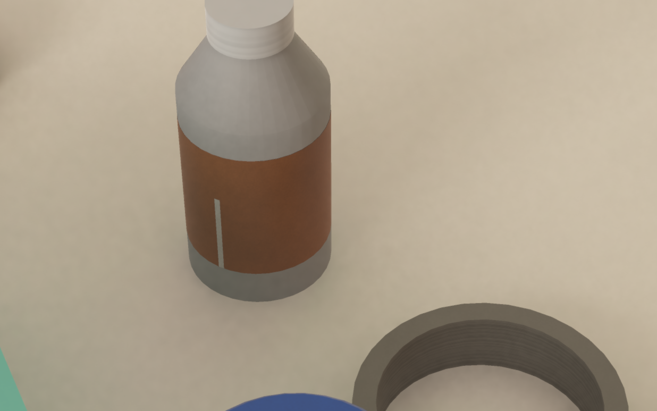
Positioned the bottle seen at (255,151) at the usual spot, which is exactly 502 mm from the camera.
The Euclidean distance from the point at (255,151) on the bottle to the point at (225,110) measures 15 mm.
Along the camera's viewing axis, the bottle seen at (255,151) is 502 mm out.
